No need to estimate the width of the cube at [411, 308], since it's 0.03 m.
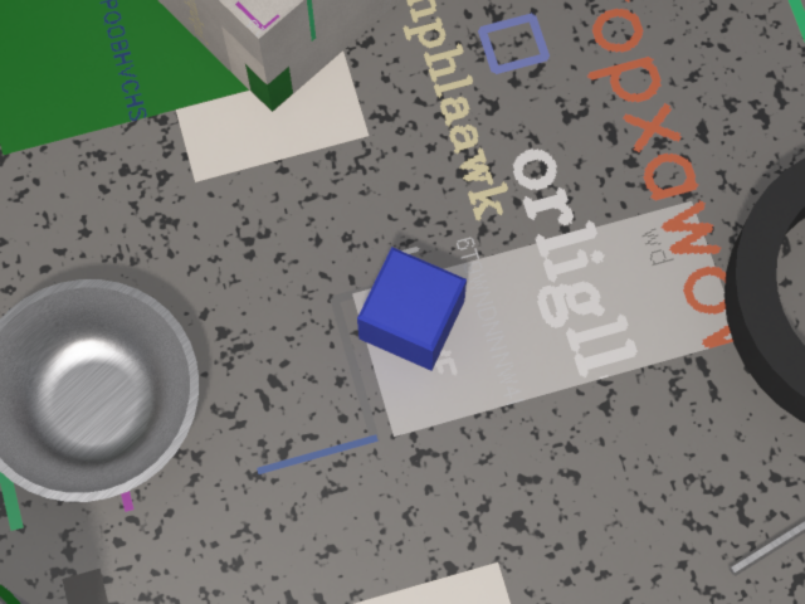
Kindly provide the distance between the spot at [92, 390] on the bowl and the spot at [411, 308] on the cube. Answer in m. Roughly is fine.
Straight line: 0.11 m.
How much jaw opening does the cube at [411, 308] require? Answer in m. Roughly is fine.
I'll go with the given 0.03 m.
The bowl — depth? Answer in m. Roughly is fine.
That's 0.59 m.
